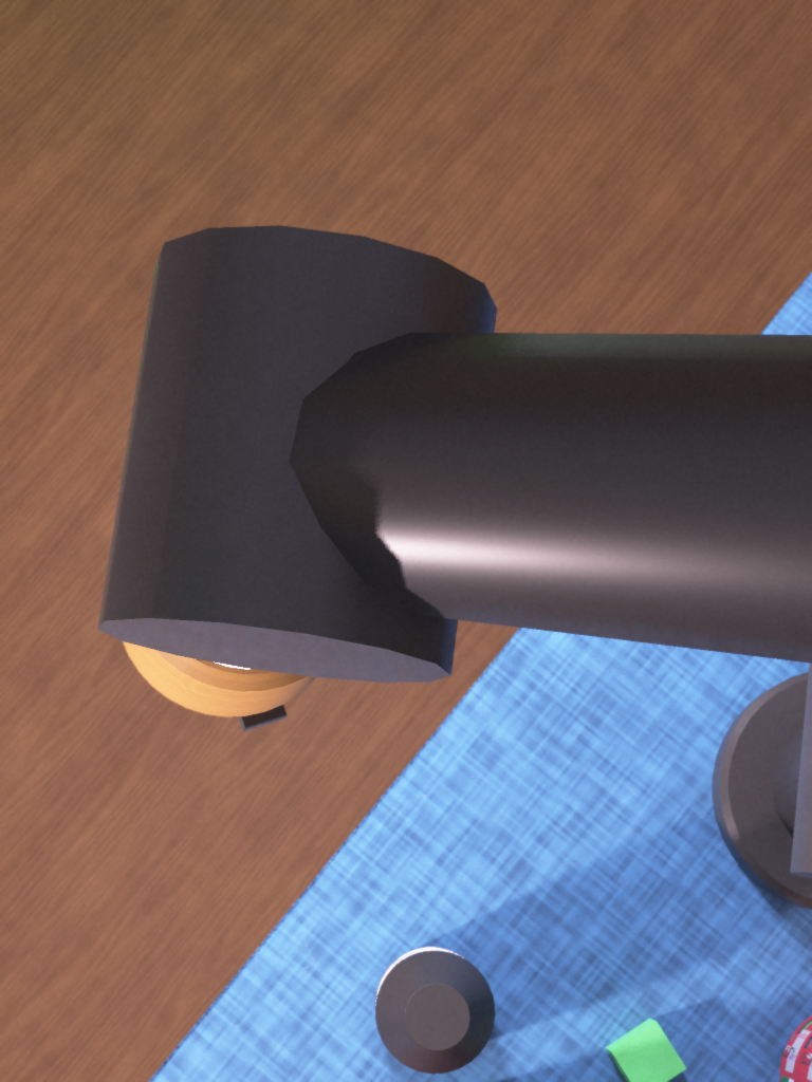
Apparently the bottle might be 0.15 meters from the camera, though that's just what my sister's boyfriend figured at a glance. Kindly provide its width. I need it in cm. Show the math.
Distance: about 97.4 cm
Edges: (375, 1010), (494, 1010)
Size in pixels = 494 - 375 = 119 px
Focal length: about 2010 px
Real size = distance * size in pixels / focal length = 97.4 * 119 / 2010 = 5.8 cm
